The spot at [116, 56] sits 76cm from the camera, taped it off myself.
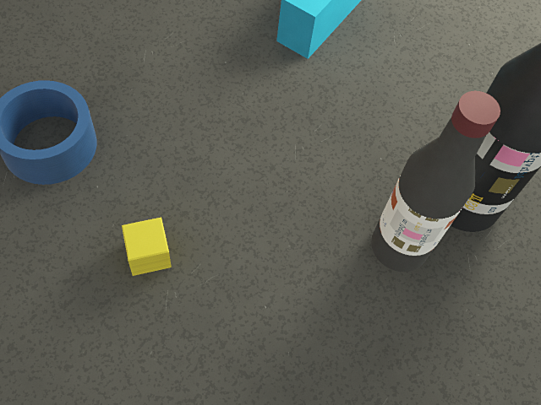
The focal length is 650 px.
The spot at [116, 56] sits 76cm from the camera.
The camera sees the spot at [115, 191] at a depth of 67cm.
